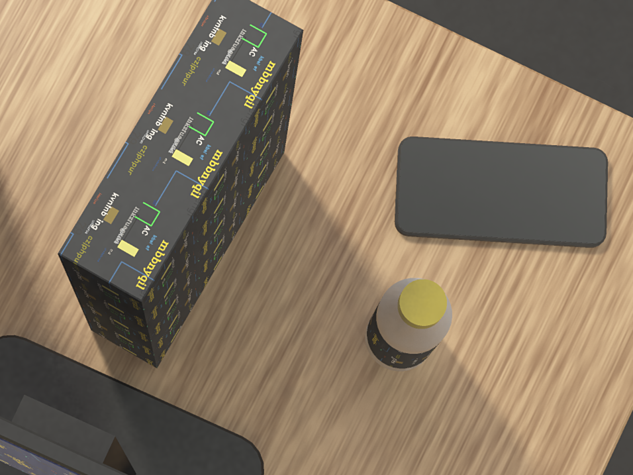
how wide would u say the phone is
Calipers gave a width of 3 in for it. 3 in
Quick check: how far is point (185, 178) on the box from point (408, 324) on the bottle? 8 in
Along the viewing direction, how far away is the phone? 51 in
